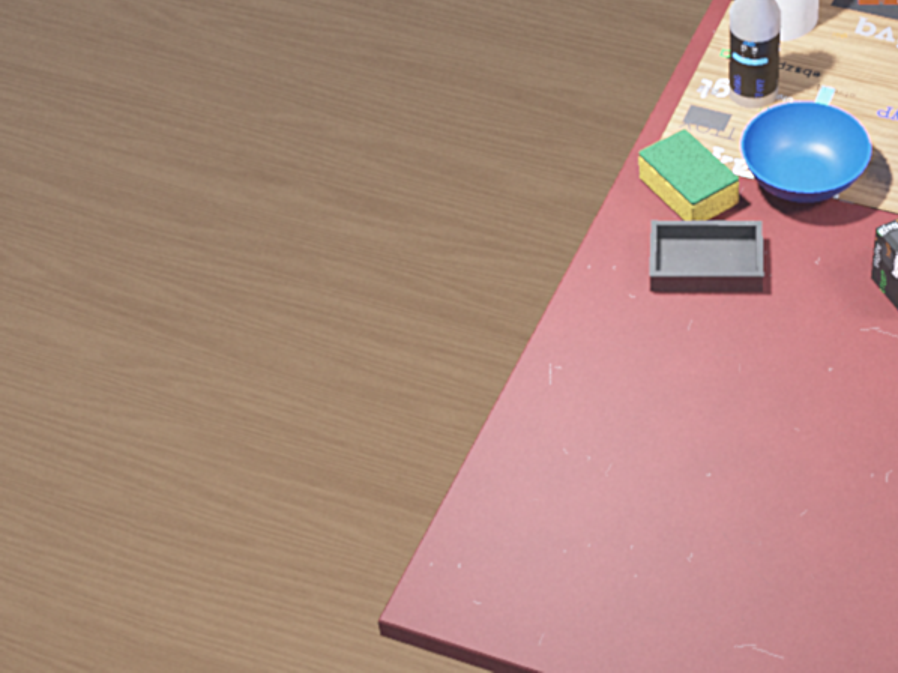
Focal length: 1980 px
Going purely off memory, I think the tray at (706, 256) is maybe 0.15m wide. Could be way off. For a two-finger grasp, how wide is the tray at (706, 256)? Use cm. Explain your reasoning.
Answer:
Distance from the camera ≈ 201.2 cm
Opposite edges: (650, 256), (762, 256)
Size in the image = 762 - 650 = 112 px
True size = distance from the camera · size in the image / focal length = 201.2 · 112 / 1980 = 11.4 cm
